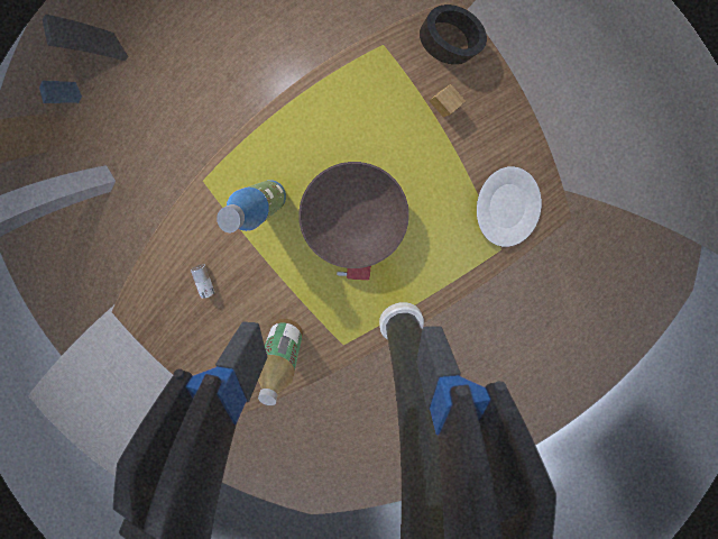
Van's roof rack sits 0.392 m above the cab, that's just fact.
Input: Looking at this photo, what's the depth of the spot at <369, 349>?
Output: 0.553 m
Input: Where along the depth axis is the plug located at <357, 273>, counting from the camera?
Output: 0.457 m
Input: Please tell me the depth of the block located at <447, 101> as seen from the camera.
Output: 0.317 m
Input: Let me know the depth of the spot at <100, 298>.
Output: 1.327 m
